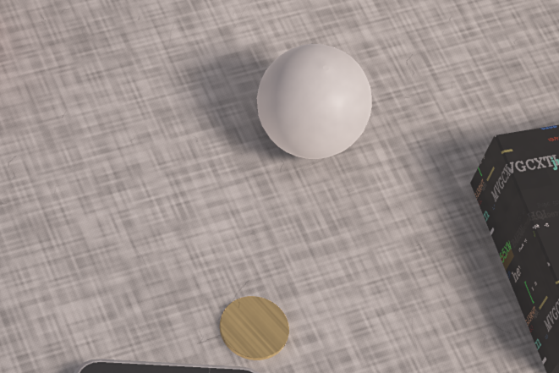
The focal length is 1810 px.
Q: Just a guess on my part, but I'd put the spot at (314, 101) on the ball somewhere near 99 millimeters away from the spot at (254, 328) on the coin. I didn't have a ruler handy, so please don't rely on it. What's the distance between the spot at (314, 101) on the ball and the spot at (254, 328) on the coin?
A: About 85 millimeters
